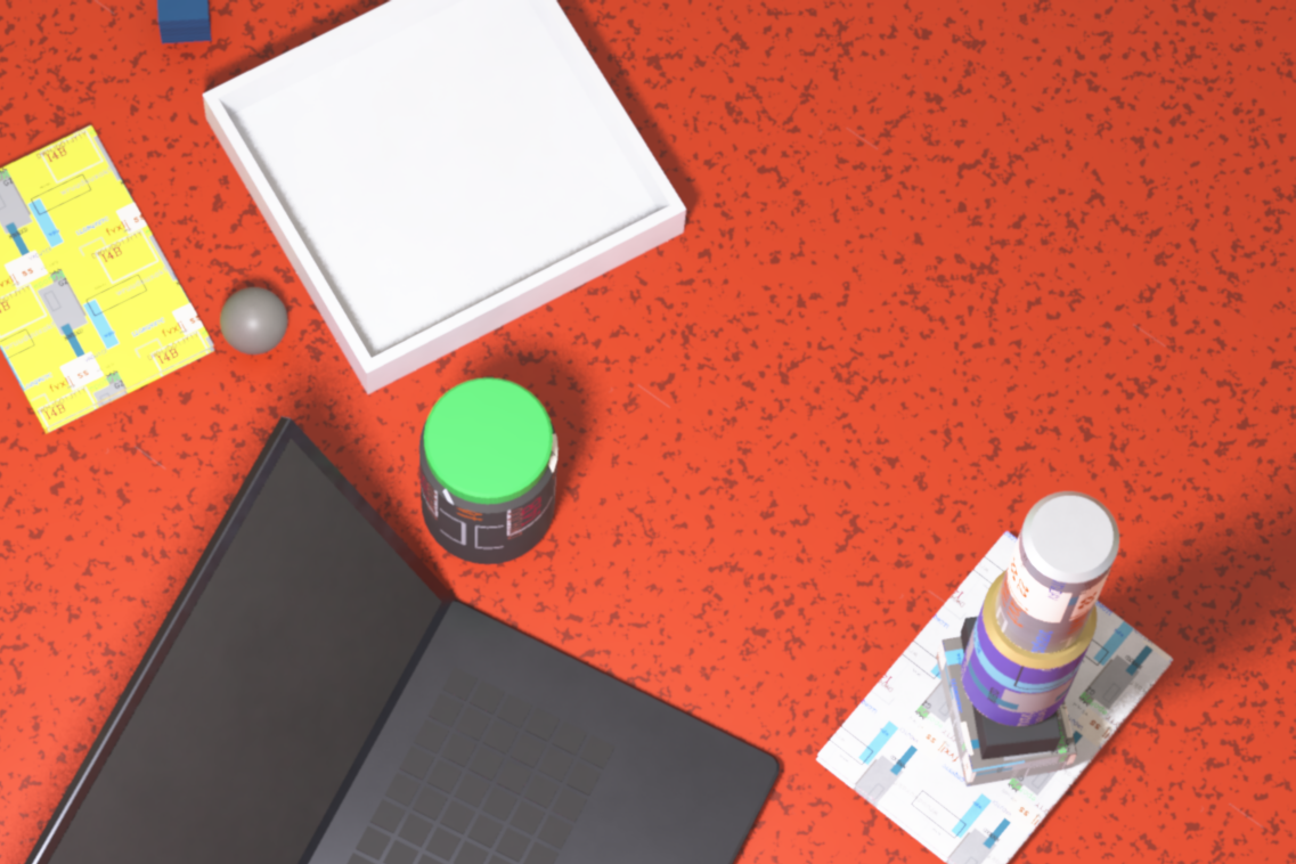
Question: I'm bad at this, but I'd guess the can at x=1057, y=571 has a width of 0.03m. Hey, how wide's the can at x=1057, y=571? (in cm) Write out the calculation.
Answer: Depth ≈ 227.2 cm
Edges: (1012, 556), (1100, 589)
Span in the image = √((1100 - 1012)² + (589 - 556)²) = 94 px
Focal length ≈ 4150 px
Actual span = depth × span in the image / focal length = 227.2 × 94 / 4150 = 5.1 cm
